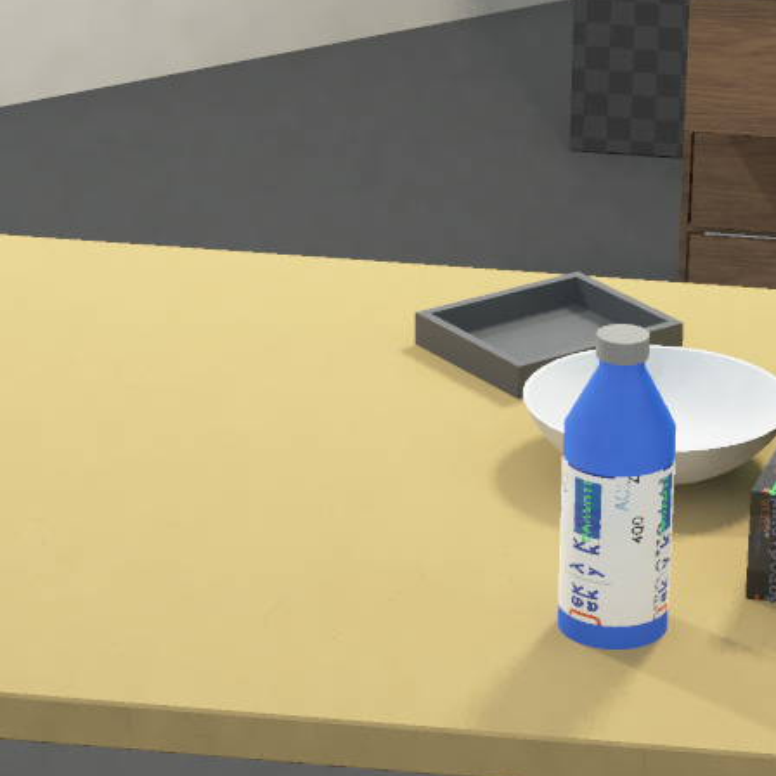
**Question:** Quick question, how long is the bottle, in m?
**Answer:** It's about 0.19 m long.

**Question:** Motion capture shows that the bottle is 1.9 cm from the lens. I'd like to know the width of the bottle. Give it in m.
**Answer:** roughly 0.06 m

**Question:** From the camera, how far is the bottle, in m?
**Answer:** I think there's been a mix-up: it looks like 1.91 m, not 1.9 cm.

